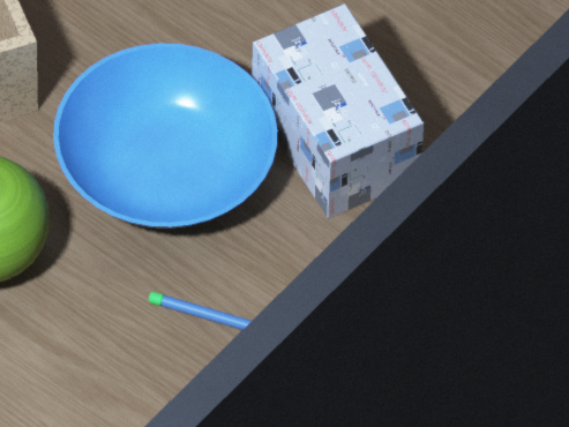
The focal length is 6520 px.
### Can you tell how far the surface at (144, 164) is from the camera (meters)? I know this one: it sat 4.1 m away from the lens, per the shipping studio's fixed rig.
4.1 m.

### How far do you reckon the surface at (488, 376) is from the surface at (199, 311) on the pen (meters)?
0.4 m.

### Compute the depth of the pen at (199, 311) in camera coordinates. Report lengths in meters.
4 m.

